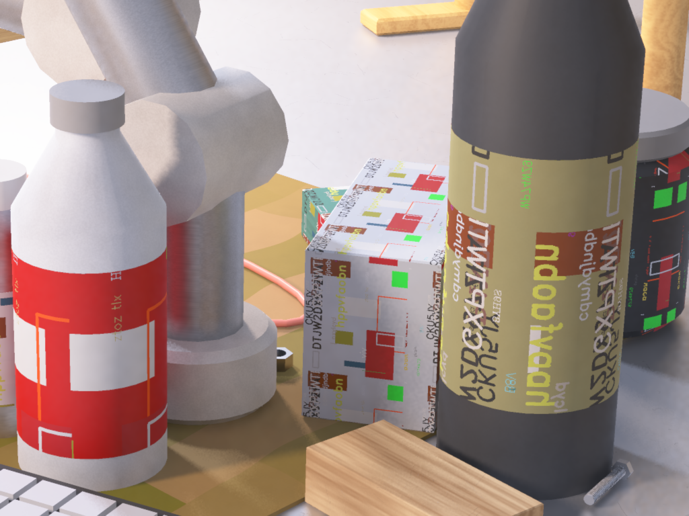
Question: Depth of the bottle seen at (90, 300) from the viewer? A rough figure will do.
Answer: approximately 90 centimetres

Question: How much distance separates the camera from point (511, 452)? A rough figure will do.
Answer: approximately 93 centimetres

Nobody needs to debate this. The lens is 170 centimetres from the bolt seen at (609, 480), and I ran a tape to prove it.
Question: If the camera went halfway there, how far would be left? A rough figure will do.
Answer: 85 centimetres

